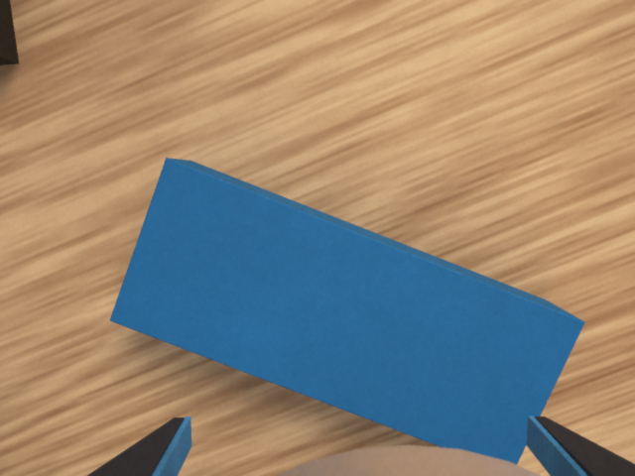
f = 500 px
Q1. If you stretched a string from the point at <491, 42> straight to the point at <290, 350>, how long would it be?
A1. That's roughly 13.6 centimeters.

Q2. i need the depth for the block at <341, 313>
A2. Estimated at 16.8 centimeters.

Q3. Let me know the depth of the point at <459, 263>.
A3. It's about 19.7 centimeters away.

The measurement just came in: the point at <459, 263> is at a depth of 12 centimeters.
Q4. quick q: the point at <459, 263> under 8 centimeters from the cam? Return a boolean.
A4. false

